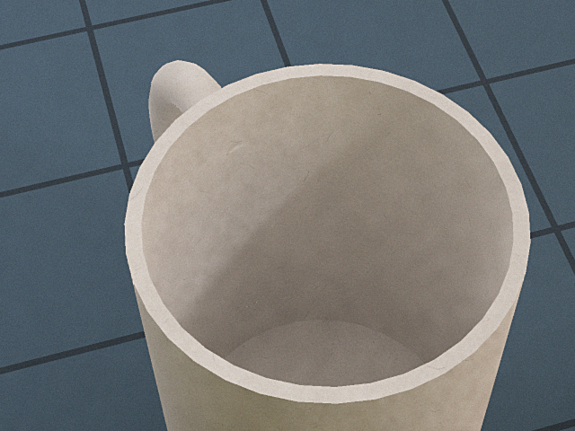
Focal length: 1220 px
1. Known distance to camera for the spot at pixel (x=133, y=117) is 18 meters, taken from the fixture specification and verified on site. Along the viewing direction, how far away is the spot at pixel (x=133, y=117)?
I think there's been a mix-up: it looks like 0.366 meters, not 18 meters.
